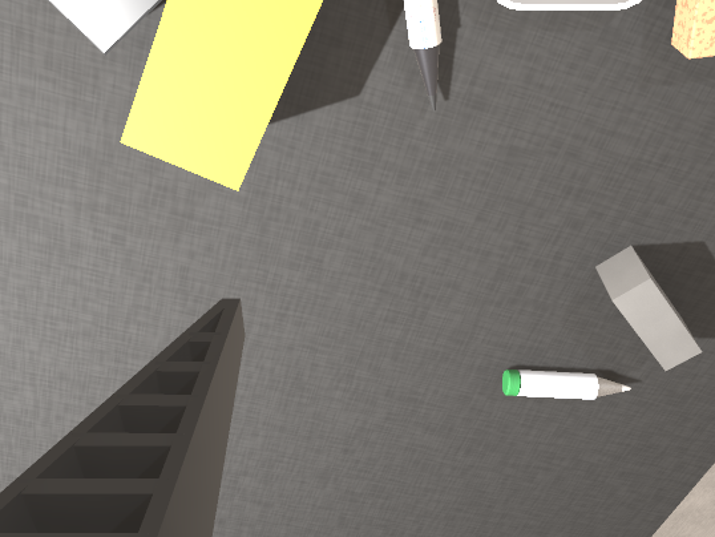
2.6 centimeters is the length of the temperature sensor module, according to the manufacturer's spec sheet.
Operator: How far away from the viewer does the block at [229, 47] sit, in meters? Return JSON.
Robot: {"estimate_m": 0.298}
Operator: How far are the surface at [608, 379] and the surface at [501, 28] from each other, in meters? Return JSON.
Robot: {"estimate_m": 0.255}
